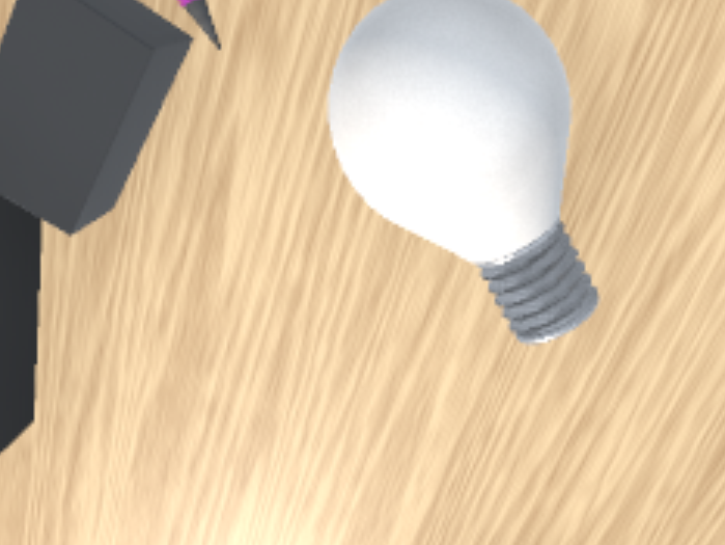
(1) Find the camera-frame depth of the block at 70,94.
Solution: 22.2 centimeters
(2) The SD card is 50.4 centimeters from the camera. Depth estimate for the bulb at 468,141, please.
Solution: 17.7 centimeters
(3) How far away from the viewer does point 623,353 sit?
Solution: 24.7 centimeters
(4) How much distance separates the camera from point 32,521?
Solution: 31.1 centimeters
